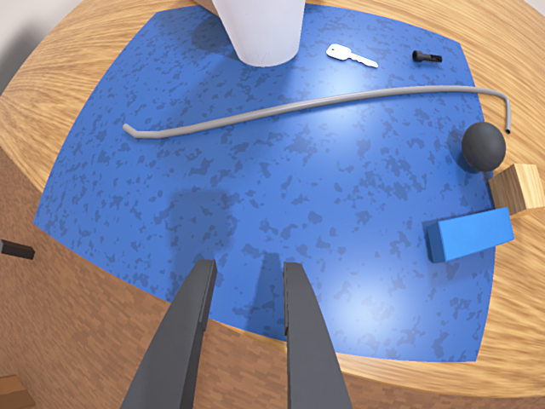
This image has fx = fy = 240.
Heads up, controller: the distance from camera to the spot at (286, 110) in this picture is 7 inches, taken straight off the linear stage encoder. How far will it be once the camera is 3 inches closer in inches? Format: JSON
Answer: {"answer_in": 4}
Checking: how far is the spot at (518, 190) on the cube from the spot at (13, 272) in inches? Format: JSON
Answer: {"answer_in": 85}
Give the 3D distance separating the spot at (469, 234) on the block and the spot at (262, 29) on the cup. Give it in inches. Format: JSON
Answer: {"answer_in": 8}
